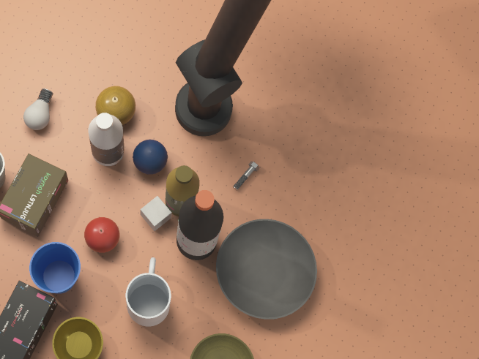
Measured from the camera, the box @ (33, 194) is 6 feet away.
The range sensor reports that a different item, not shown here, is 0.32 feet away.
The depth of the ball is 6 feet.
